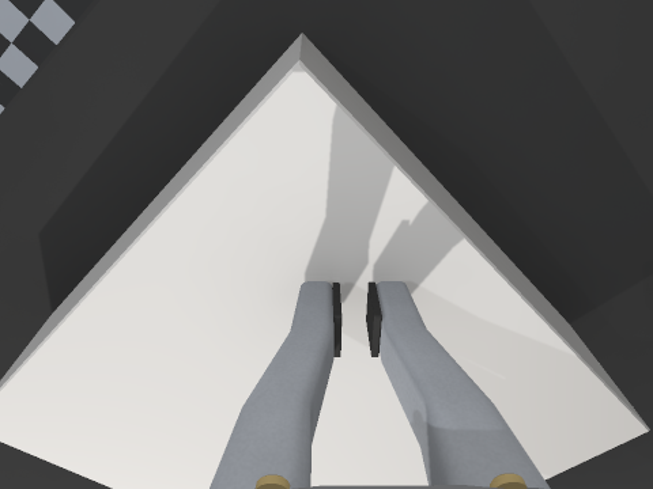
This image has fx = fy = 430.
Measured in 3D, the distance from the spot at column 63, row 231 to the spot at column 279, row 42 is 5.1 in.
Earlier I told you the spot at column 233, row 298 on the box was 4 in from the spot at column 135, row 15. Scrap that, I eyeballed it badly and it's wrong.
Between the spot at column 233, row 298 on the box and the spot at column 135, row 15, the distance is 4.2 in.
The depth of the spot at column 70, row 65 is 6.3 in.
